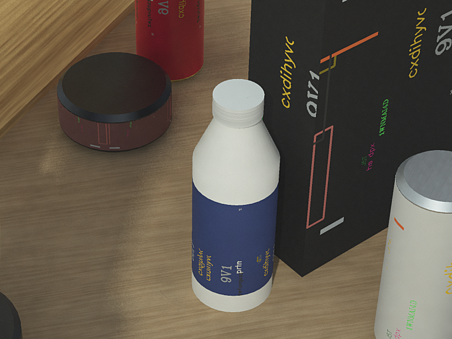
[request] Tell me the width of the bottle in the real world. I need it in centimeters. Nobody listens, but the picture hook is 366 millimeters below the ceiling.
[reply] 5.1 cm
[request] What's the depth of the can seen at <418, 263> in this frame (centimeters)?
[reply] 76.2 cm
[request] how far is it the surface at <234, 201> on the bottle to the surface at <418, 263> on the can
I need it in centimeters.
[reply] 11.4 cm
